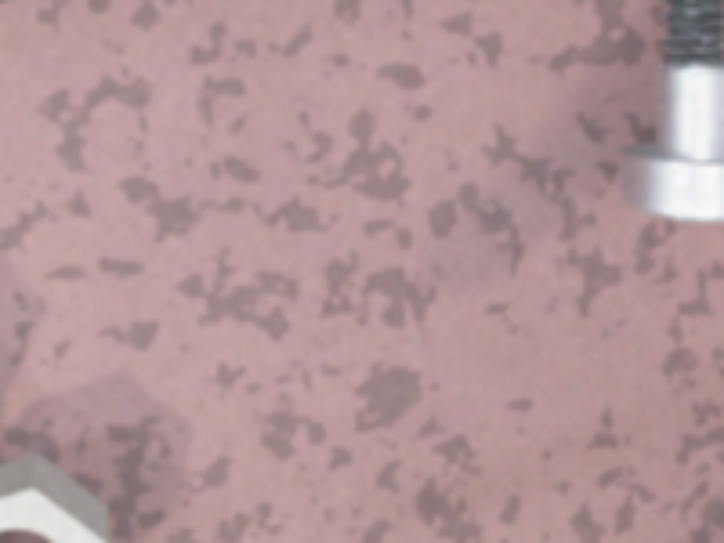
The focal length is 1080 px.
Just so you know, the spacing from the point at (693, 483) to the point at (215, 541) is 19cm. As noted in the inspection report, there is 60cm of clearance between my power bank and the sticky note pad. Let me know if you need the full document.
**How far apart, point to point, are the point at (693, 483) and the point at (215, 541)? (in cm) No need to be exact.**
Straight line: 19cm.

